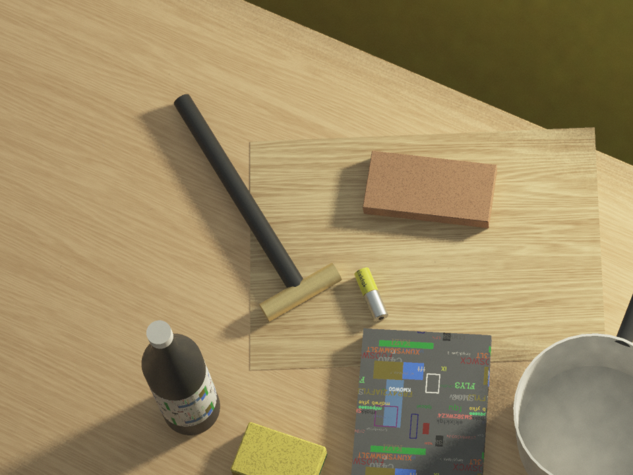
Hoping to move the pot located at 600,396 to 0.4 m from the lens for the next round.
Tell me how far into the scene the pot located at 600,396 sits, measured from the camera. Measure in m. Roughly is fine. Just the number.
3.4
